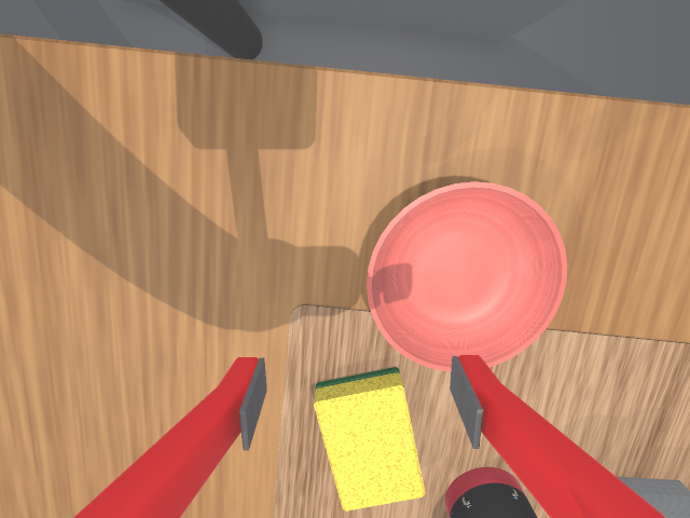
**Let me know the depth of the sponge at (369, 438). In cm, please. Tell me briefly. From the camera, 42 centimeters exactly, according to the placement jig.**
The depth is 42 cm.

